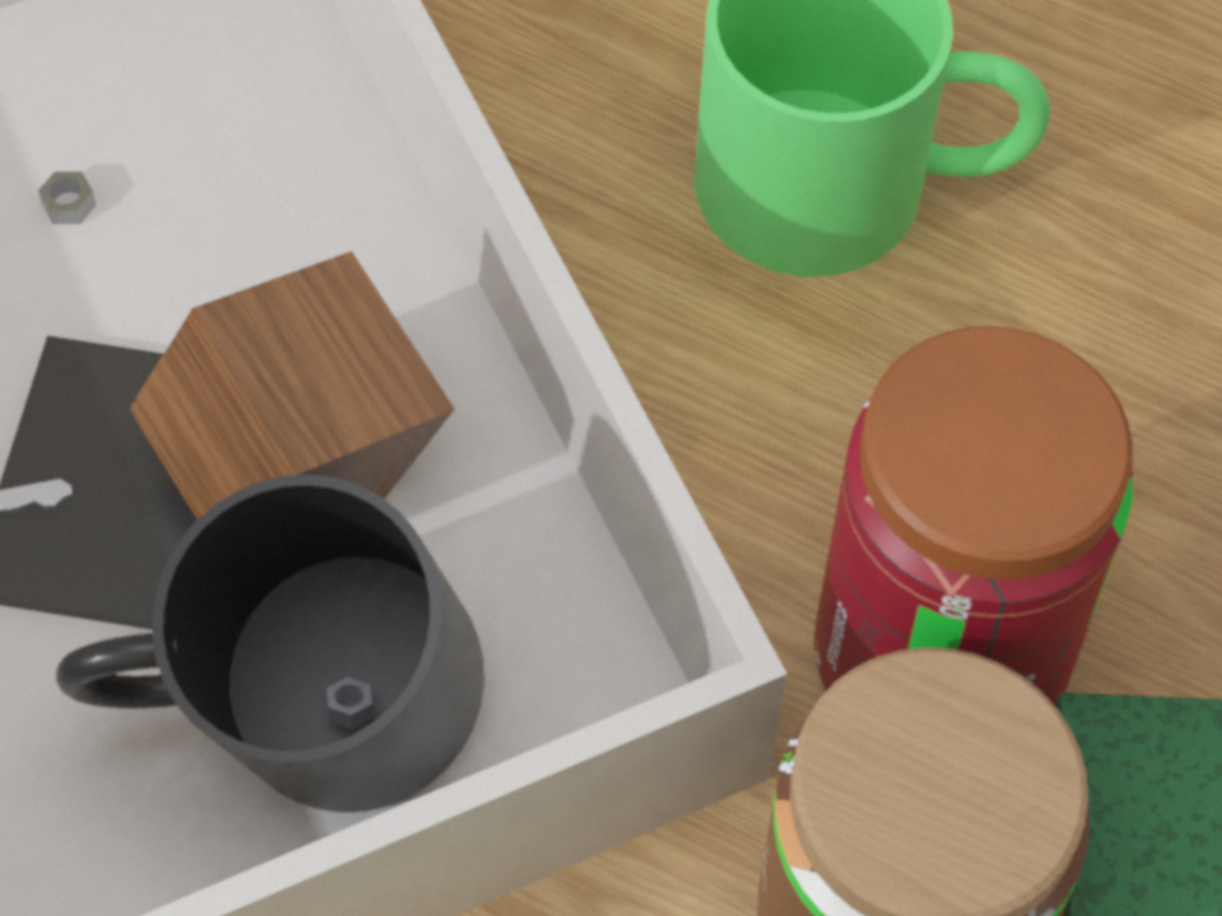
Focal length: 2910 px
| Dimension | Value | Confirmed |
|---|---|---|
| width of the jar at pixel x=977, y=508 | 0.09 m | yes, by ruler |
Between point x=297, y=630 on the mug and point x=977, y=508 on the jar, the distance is 0.263 m.
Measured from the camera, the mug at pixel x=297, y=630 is 1.029 m away.
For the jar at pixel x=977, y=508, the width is 0.09 m.
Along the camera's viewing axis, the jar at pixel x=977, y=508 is 0.908 m out.
